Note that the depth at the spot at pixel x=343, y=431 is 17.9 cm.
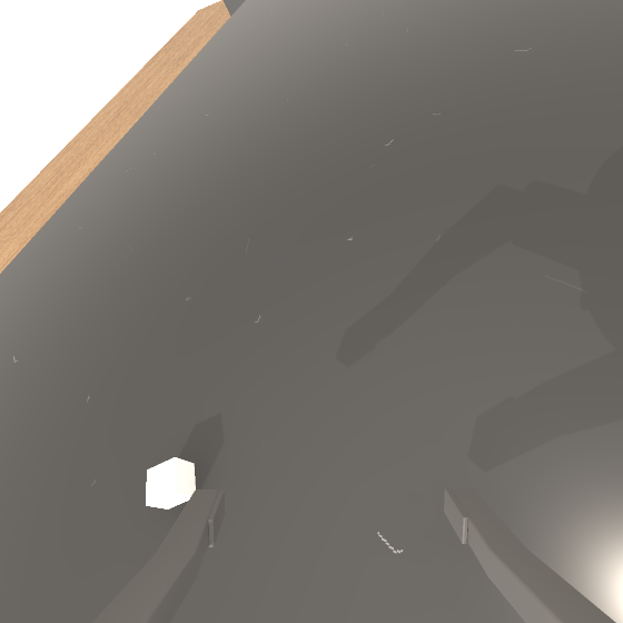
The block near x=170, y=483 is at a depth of 18 cm.
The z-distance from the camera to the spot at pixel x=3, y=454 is 26.8 cm.
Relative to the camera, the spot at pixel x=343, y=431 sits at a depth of 17.9 cm.
